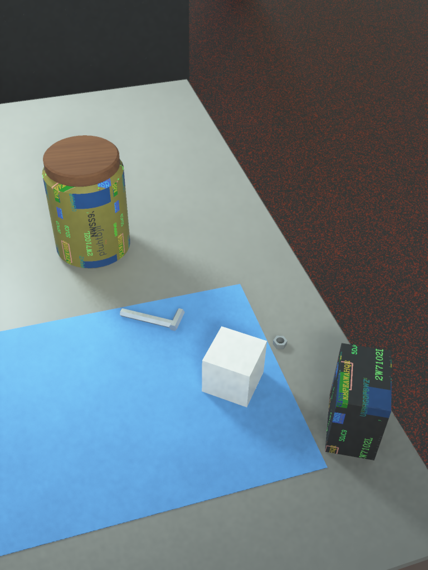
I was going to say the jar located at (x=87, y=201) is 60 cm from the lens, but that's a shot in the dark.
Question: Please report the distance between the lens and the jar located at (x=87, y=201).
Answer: The jar located at (x=87, y=201) is at a depth of 70.9 cm.

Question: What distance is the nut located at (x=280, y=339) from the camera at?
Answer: The nut located at (x=280, y=339) sits 70.5 cm from the camera.

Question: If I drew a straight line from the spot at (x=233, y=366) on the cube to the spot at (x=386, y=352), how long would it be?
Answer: Taking depth into account, the spot at (x=233, y=366) on the cube and the spot at (x=386, y=352) are 13.9 cm apart.

